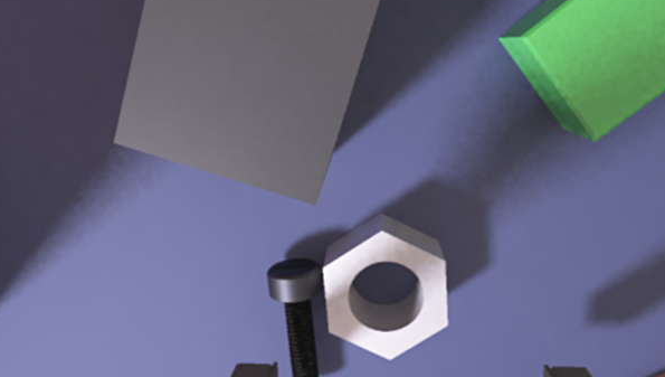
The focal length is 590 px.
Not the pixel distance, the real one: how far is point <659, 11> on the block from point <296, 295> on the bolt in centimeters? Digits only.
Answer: 11.2
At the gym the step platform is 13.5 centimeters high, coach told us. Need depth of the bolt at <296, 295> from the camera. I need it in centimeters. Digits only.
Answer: 16
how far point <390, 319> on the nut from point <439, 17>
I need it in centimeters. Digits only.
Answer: 8.4
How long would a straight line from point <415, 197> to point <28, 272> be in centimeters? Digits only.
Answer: 11.7
